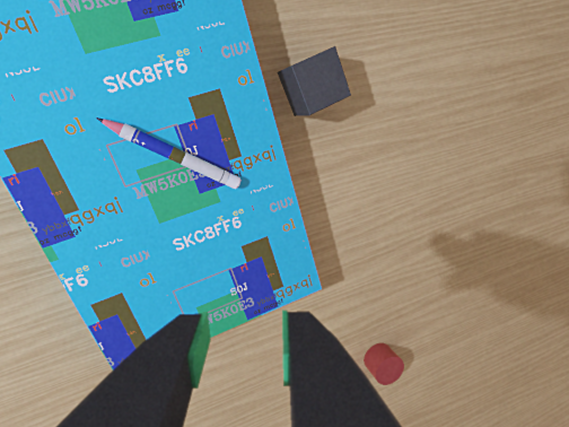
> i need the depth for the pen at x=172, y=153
8.3 inches.
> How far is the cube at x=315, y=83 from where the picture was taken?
9.1 inches.
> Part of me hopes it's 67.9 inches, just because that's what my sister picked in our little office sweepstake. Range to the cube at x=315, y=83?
9.1 inches.
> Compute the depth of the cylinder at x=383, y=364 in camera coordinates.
13.1 inches.
